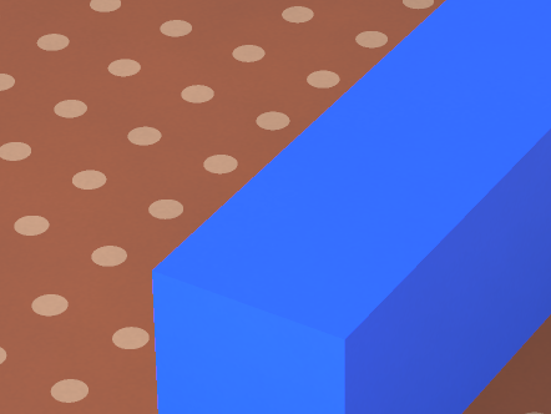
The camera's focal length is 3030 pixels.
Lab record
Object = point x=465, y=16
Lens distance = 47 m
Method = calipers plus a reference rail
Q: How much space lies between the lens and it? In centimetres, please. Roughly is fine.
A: 47 m can't be right. It looks like about 47 centimetres.
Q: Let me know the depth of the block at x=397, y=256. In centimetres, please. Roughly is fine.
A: 41 centimetres
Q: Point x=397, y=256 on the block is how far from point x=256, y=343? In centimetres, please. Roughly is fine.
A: 2 centimetres
